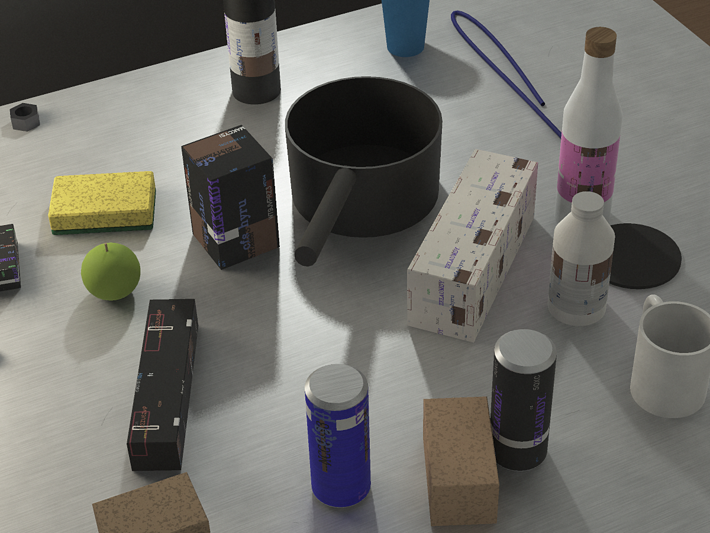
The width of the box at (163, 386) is 0.05 meters.
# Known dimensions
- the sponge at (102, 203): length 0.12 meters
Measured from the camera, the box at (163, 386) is 1.38 meters away.
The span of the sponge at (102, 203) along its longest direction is 0.12 meters.
